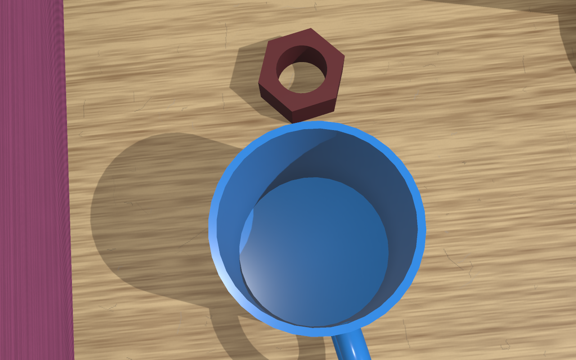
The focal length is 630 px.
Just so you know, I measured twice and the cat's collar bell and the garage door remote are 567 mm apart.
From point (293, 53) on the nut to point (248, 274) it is 112 mm.
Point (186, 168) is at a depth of 320 mm.
